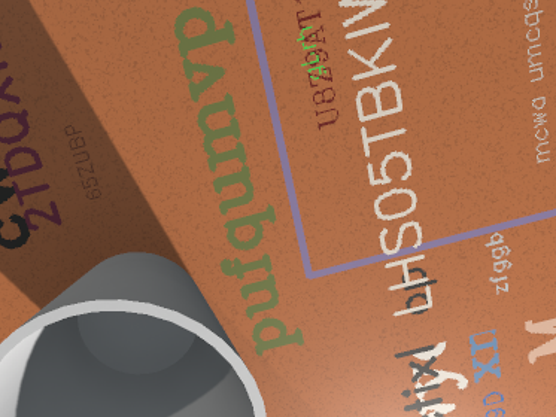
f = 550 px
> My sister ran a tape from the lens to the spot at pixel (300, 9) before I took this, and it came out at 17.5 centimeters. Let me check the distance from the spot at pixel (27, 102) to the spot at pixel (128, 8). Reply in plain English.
As the crow flies, the spot at pixel (27, 102) to the spot at pixel (128, 8) is 4.2 centimeters.
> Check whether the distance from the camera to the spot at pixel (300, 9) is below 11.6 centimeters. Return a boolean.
false
